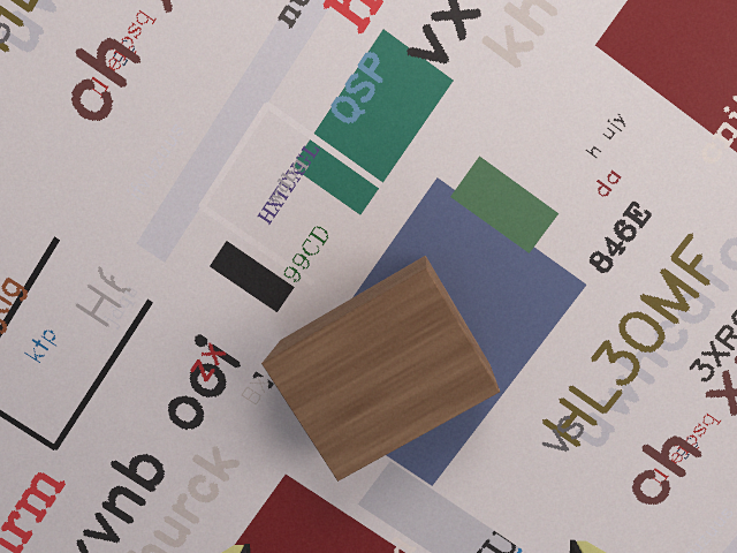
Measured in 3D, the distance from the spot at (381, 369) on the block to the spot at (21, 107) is 0.16 m.
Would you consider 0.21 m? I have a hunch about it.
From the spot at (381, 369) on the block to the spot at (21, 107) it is 0.16 m.
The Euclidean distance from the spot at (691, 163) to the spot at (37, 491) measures 0.29 m.
